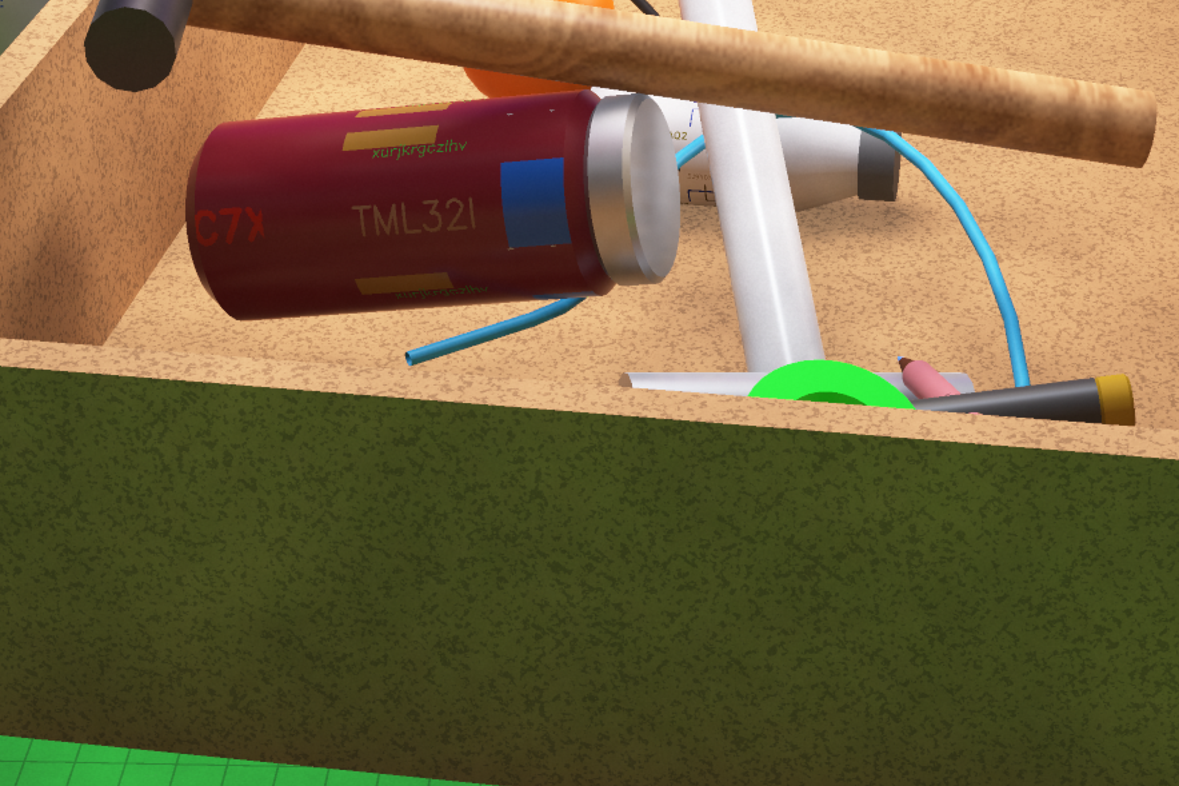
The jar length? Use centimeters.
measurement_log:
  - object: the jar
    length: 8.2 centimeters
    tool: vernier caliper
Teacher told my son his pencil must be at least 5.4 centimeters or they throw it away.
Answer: 8.2 centimeters
